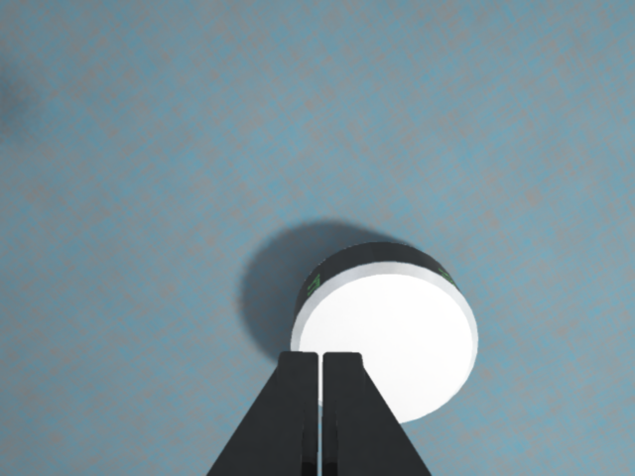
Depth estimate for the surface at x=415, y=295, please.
8.1 inches
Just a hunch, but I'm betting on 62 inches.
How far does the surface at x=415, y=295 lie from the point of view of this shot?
8.1 inches
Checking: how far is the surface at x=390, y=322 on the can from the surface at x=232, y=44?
5.4 inches
